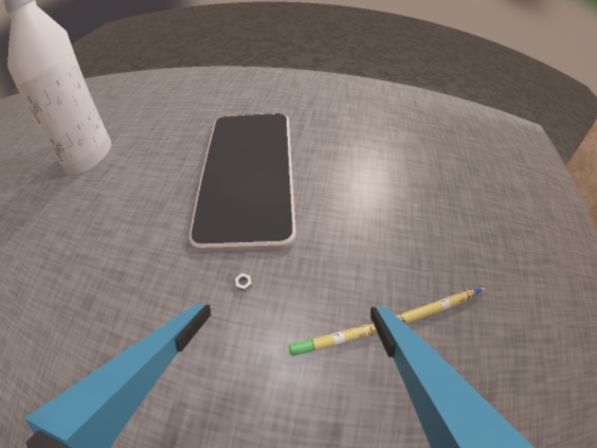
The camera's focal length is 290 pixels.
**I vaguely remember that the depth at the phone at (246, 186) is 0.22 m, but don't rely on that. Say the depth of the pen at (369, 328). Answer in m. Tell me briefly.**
Approximately 0.161 m.

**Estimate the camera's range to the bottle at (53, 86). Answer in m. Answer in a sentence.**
It's about 0.174 m away.

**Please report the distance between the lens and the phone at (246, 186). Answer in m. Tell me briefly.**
About 0.224 m from the camera.

